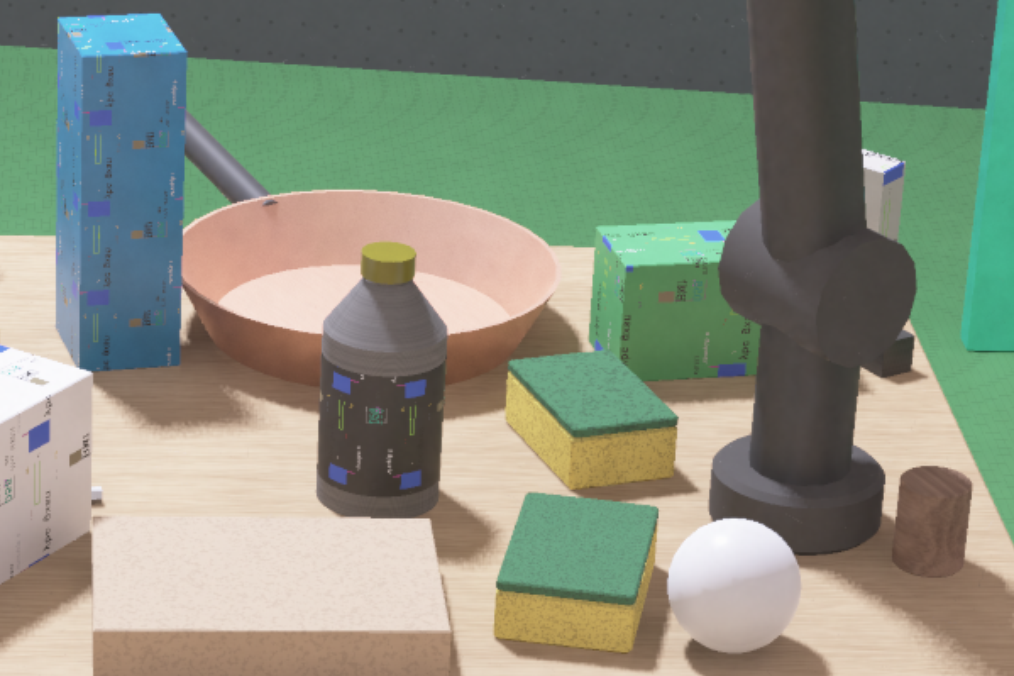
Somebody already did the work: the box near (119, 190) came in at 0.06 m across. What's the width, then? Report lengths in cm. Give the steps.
Real size: about 6.0 cm (from the question)
So the width is 6.0 cm.
